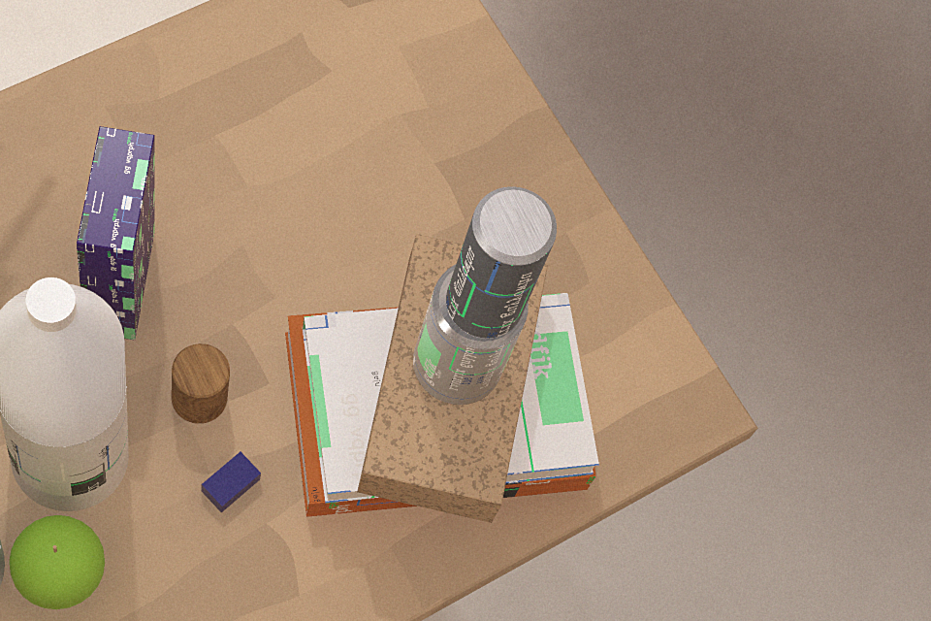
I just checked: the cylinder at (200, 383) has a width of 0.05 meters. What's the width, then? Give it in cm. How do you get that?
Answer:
Physical span = 5.0 cm (as stated)
There's nothing to calculate: the width is 5.0 cm.
